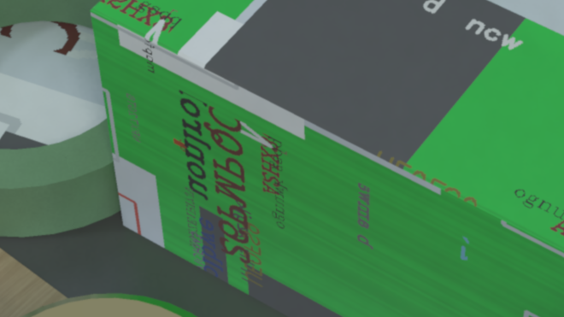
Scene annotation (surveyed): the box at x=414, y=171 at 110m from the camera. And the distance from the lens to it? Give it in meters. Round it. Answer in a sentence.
About 0.45m, going by the photo. Is 110m a typo?

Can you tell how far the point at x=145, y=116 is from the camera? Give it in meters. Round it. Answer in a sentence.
The camera is 0.51m from the point at x=145, y=116.

